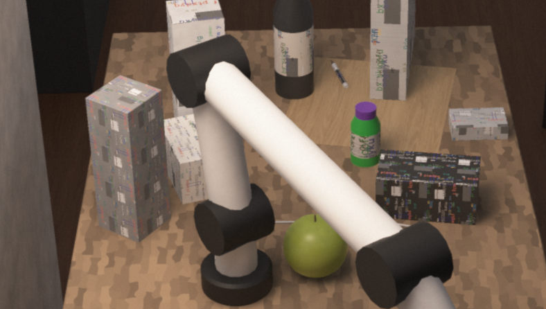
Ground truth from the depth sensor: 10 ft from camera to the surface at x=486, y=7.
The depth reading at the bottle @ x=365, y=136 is 5 ft.
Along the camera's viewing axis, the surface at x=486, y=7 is 10 ft out.
